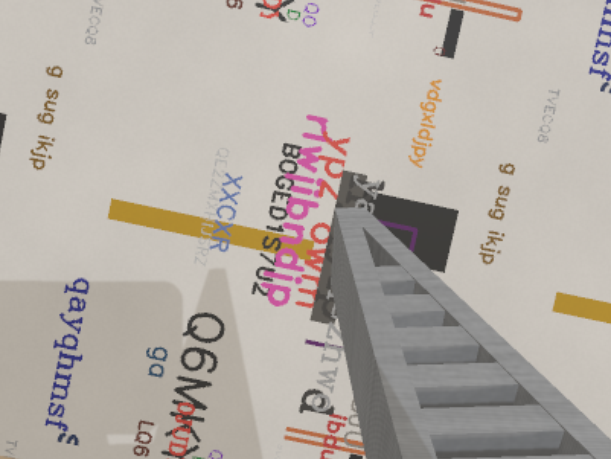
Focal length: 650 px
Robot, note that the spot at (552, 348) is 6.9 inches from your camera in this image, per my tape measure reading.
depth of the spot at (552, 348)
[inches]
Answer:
The stated value is 6.9 inches.
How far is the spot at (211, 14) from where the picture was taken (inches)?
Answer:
6.1 inches from the camera.
